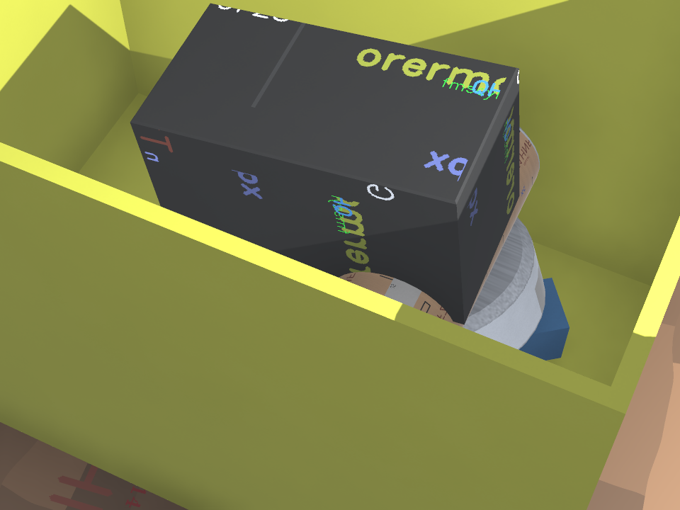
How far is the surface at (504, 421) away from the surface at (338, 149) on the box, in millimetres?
Somewhere around 128 millimetres.

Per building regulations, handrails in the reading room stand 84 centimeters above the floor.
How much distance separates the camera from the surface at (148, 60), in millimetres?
Its depth is about 641 millimetres.

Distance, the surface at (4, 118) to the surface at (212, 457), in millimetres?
Estimated: 188 millimetres.

